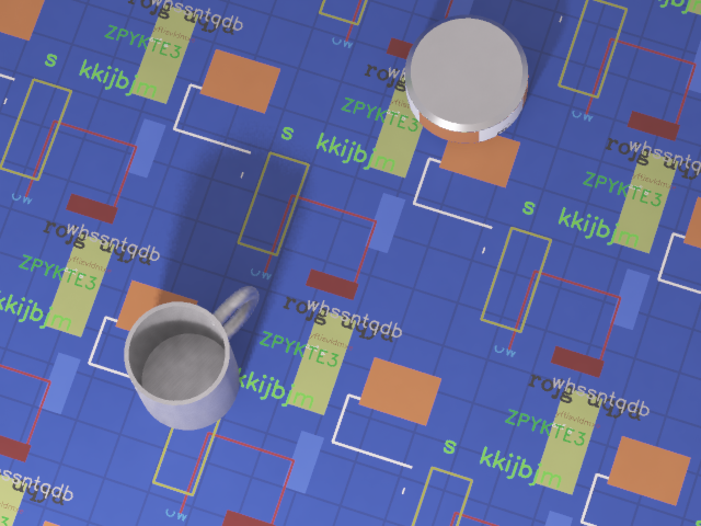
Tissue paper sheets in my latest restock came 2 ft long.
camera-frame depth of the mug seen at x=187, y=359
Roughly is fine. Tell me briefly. The depth at the mug seen at x=187, y=359 is 6 ft.
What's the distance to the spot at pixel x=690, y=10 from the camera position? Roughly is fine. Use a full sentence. Measured from the camera, the spot at pixel x=690, y=10 is 7 ft away.
